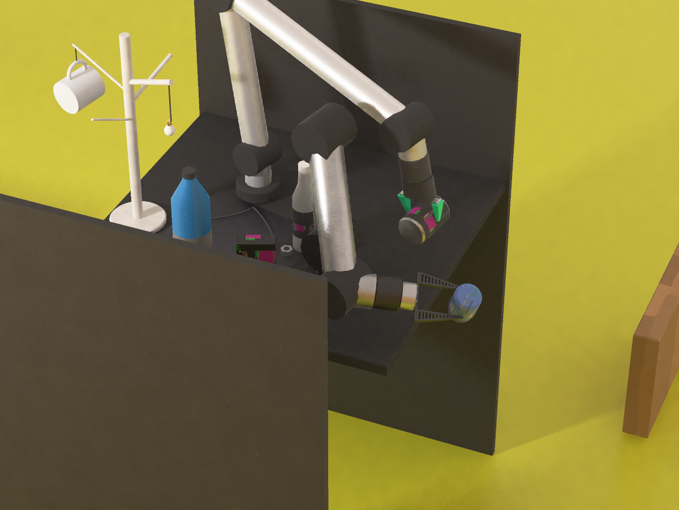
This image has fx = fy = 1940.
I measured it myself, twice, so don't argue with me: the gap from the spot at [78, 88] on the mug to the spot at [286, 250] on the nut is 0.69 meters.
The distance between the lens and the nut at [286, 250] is 5.09 meters.
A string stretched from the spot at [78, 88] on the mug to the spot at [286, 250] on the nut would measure 0.69 meters.
